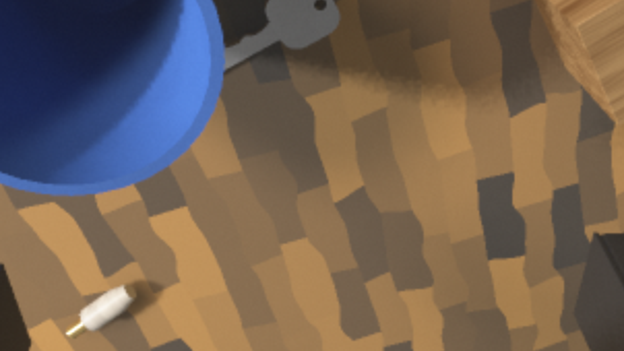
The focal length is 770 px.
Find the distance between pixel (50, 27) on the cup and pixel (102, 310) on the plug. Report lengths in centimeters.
11.9 centimeters.
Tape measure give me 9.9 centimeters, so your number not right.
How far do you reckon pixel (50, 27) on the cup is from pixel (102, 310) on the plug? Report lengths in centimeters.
9.9 centimeters.
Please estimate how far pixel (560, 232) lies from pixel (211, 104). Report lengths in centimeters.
16.3 centimeters.
